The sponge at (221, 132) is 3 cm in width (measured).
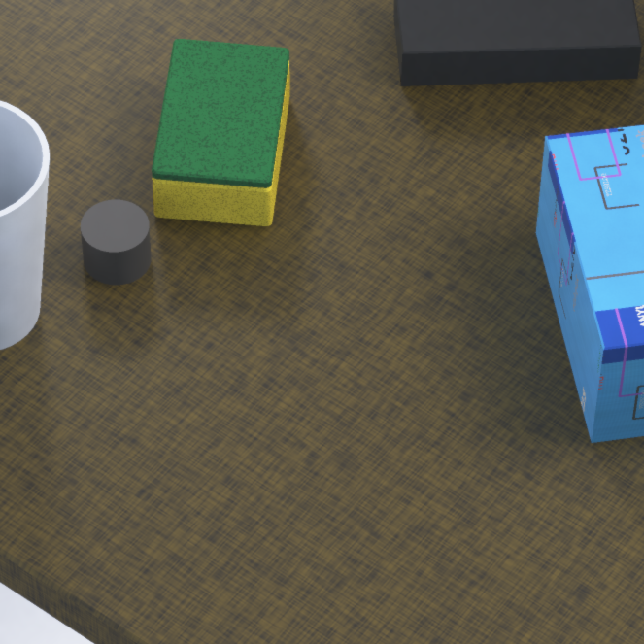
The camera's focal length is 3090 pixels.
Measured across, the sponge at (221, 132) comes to 3 cm.
